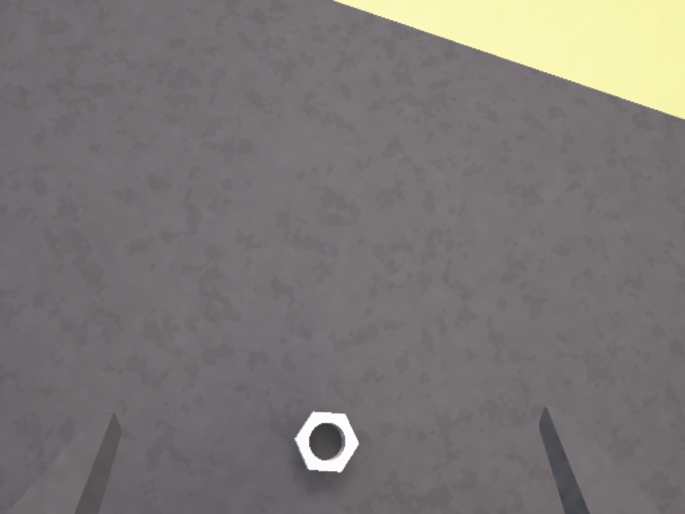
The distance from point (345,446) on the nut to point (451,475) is 4 cm.
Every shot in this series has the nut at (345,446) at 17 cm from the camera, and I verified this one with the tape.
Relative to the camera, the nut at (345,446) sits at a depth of 17 cm.
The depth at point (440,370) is 19 cm.
